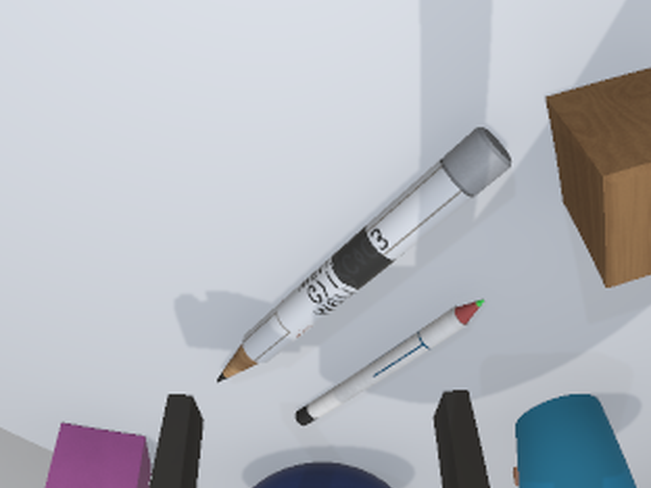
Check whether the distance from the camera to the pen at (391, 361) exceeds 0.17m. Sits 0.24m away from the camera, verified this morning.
Yes.
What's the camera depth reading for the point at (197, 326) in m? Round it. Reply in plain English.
That's 0.23m.
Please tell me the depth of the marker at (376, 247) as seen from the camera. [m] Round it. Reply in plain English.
0.18m.
